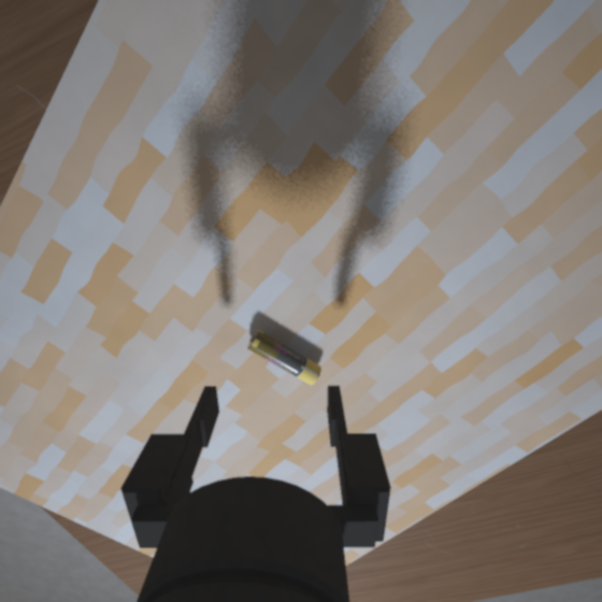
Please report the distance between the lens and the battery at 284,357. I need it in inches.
8.2
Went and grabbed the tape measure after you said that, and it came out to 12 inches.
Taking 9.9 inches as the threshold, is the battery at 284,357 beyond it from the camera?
Yes.
